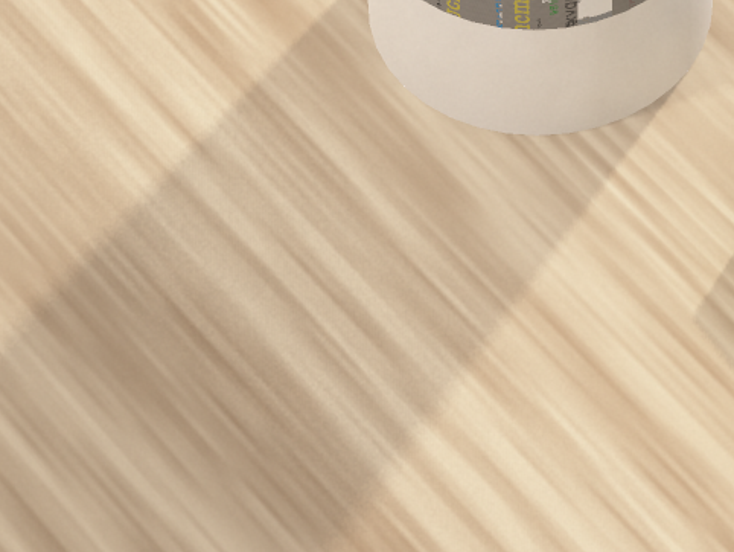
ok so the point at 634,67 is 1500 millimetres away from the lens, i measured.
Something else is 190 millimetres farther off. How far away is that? 1690 millimetres.
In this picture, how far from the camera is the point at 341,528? Roughly 1419 millimetres.
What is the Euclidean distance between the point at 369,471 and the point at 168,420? Roughly 69 millimetres.
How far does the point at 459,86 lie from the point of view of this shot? Roughly 1505 millimetres.
